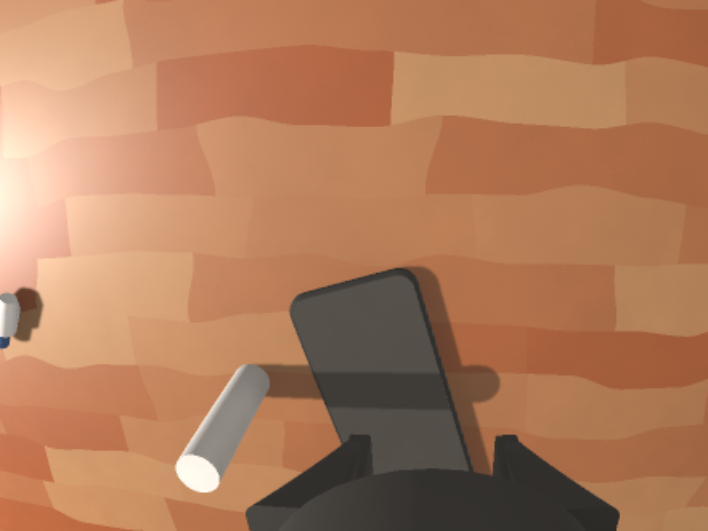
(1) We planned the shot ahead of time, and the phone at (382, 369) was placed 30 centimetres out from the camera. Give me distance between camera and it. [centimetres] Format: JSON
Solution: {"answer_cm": 30}
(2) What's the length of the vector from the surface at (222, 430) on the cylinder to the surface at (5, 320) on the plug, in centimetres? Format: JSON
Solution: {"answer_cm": 17.9}
